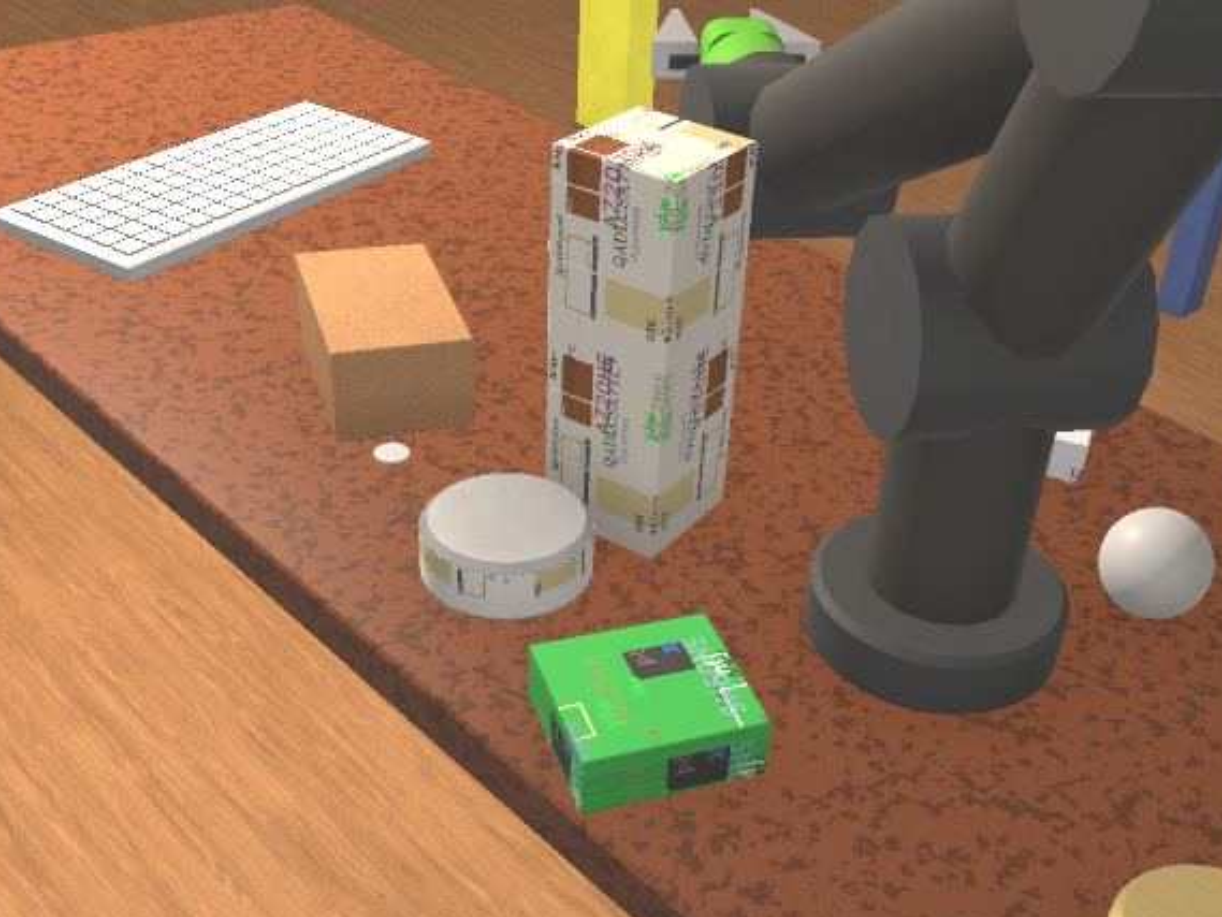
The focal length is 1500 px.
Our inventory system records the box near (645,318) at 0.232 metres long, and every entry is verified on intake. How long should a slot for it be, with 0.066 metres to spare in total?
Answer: 0.298 metres
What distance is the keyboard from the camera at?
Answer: around 1.139 metres
